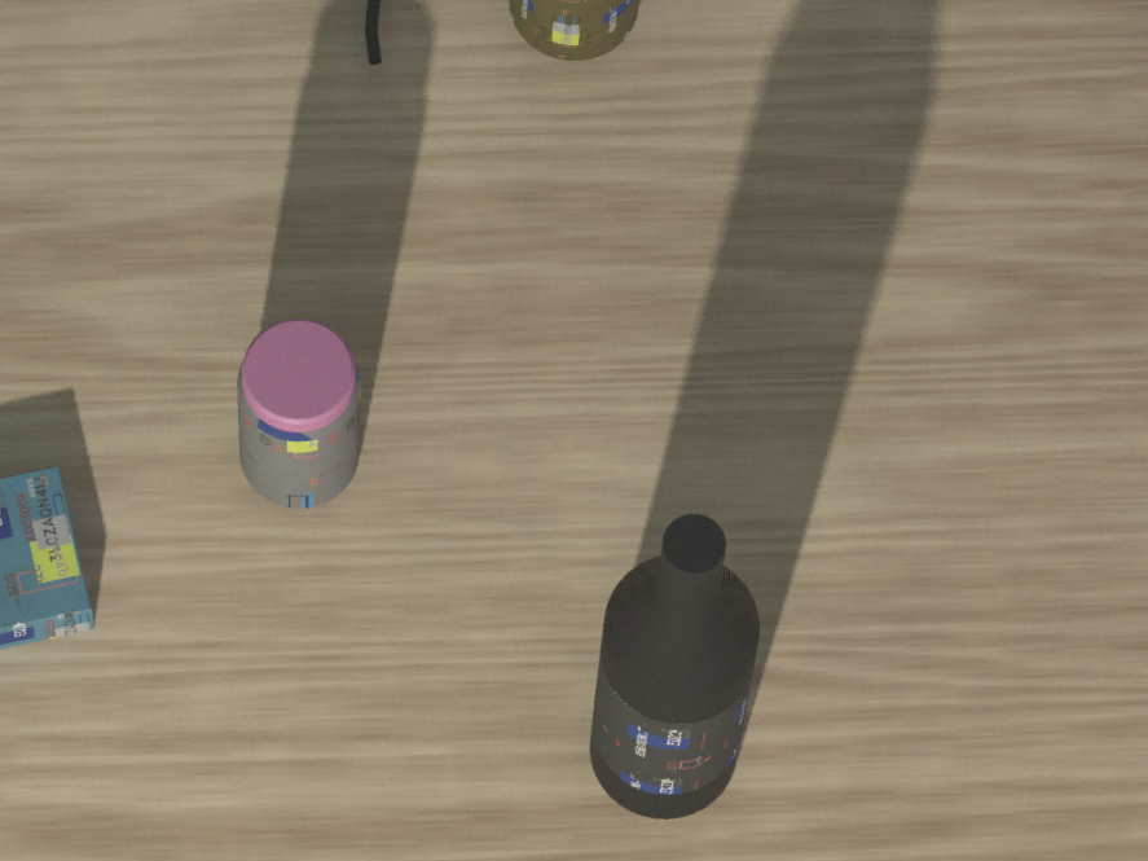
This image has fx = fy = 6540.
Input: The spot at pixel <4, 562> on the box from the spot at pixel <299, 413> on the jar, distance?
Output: 0.18 m
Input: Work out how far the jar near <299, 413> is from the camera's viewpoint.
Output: 3.3 m
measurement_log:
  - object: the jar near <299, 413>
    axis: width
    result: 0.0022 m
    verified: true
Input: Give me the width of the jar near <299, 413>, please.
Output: About 0.06 m, going by the photo. Is 0.0022 m a typo?
